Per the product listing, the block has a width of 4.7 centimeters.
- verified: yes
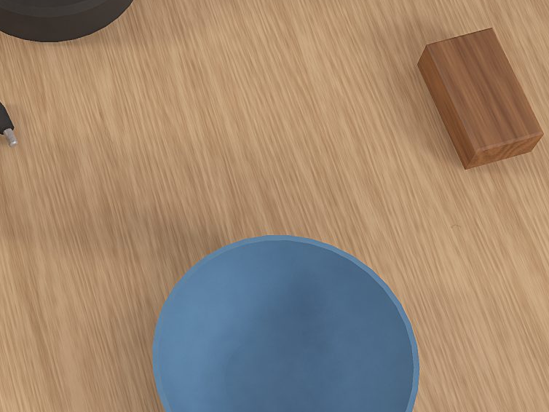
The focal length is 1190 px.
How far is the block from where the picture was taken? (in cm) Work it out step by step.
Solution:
Actual size: about 4.7 cm, as given
Edges: (440, 115), (517, 80)
Size in the image = sqrt((517 - 440)^2 + (115 - 80)^2) = 85 px
Depth = focal length * actual size / size in the image = 1190 * 4.7 / 85 = 65.8 cm
